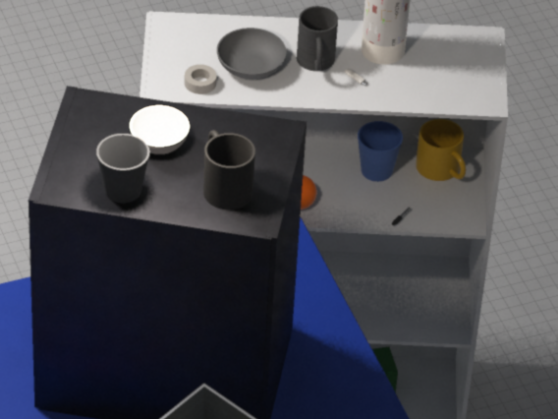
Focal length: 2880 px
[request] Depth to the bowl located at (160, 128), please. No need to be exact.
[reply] 431cm
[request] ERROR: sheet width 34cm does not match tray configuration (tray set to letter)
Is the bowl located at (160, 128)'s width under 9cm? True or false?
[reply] true
